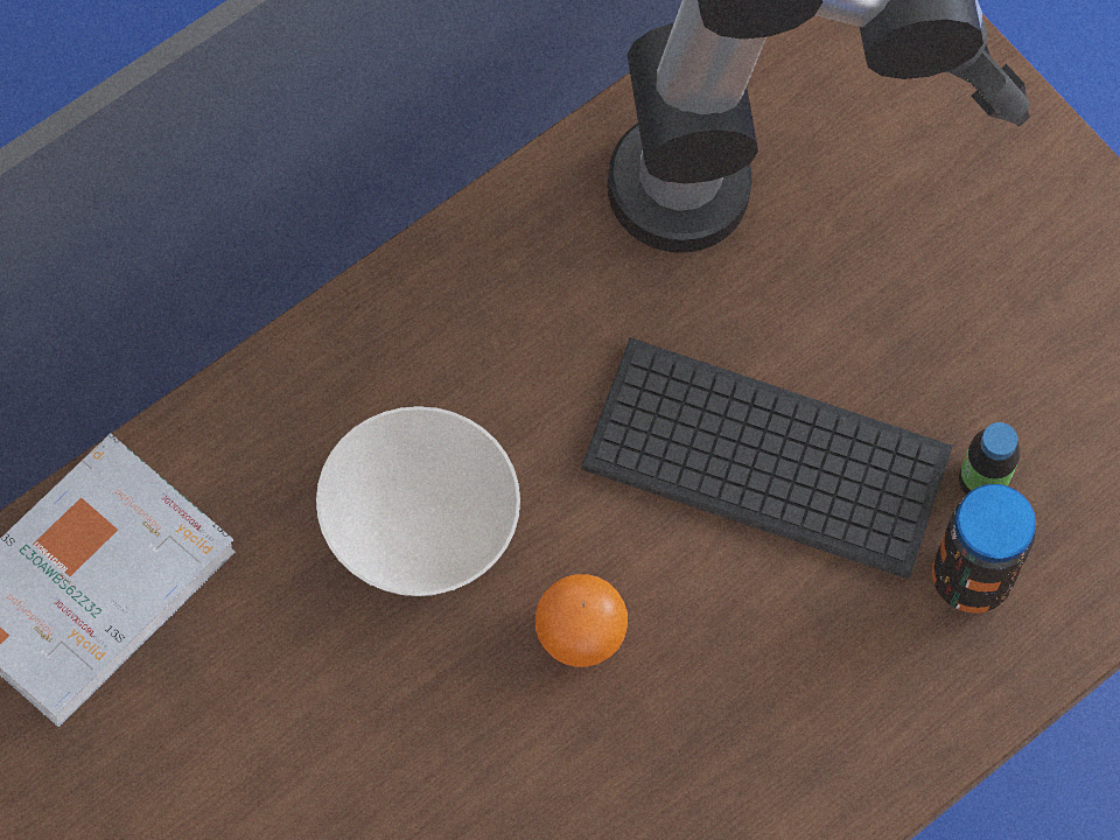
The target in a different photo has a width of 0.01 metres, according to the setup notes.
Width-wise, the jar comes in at 0.07 metres.
